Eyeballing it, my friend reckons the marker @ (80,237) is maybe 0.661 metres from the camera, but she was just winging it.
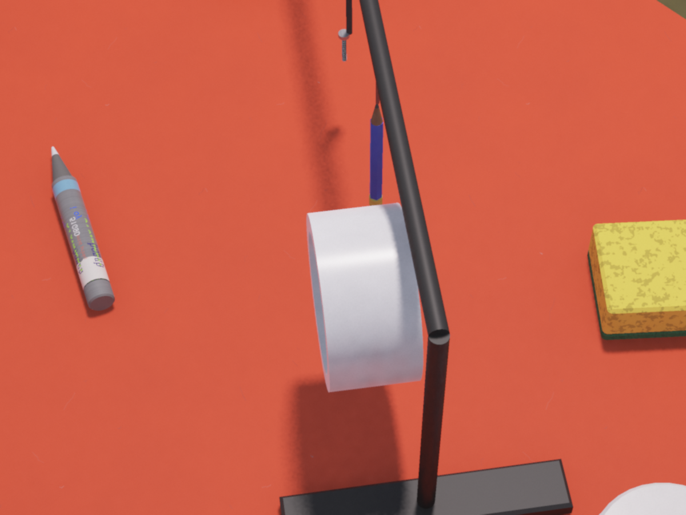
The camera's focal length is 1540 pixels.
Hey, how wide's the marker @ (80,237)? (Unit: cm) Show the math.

Distance ≈ 95.2 cm
Edge pixels: (65, 232), (90, 224)
Size in pixels = √((90 - 65)² + (232 - 224)²) = 26 px
Actual size = distance × size in pixels / focal length = 95.2 × 26 / 1540 = 1.6 cm
